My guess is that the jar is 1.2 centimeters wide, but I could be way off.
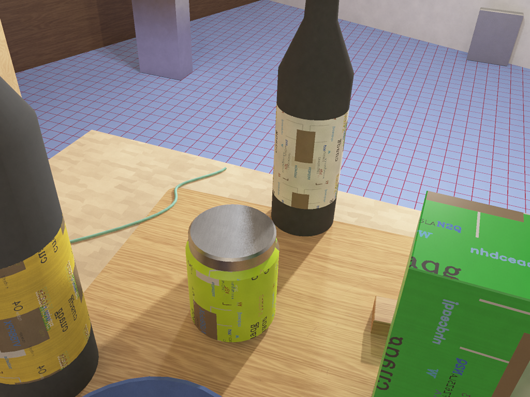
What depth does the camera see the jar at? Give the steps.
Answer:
True size: about 7.7 cm
Opposite edges: (187, 273), (277, 273)
Apparent size = 277 - 187 = 90 px
Focal length: about 510 px
Depth = focal length * true size / apparent size = 510 * 7.7 / 90 = 43.6 cm
